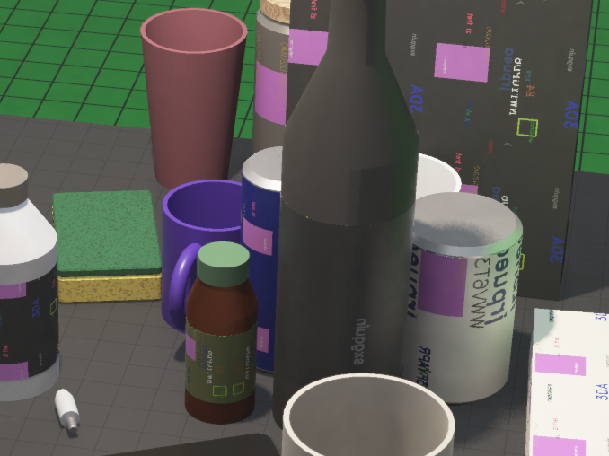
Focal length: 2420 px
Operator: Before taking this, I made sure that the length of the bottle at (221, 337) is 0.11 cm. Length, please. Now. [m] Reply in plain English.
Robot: 0.11 cm can't be right. It looks like about 0.11 m.
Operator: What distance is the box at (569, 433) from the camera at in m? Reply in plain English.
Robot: Its depth is about 1.36 m.
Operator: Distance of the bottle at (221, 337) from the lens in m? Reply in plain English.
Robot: Roughly 1.4 m from the viewpoint.
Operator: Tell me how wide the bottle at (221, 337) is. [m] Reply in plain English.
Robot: About 0.04 m across.
